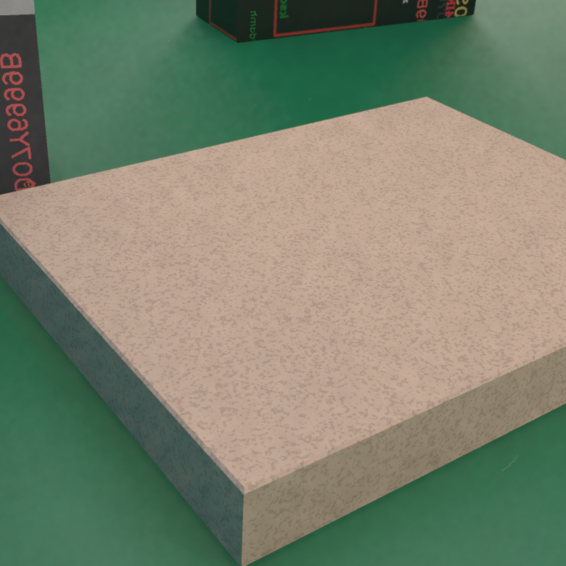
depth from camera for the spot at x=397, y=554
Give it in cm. 21.3
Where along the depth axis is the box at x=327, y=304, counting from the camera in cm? 25.7
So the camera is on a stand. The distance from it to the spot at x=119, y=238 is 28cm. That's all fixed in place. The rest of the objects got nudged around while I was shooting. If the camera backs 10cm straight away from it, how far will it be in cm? 38
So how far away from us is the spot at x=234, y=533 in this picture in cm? 20.2
